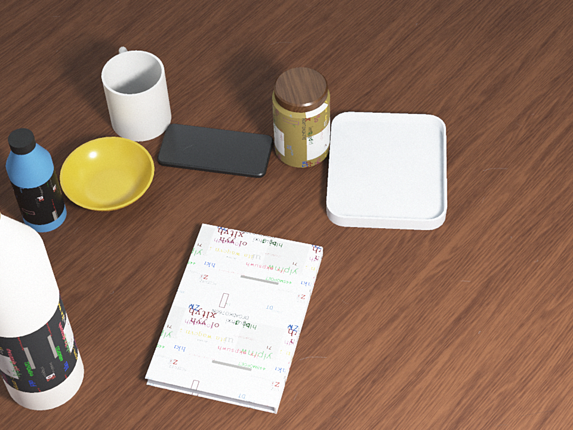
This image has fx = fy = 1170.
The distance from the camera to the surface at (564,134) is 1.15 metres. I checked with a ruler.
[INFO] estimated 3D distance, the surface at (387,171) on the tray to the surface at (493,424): 0.28 metres
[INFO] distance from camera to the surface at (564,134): 1.15 metres
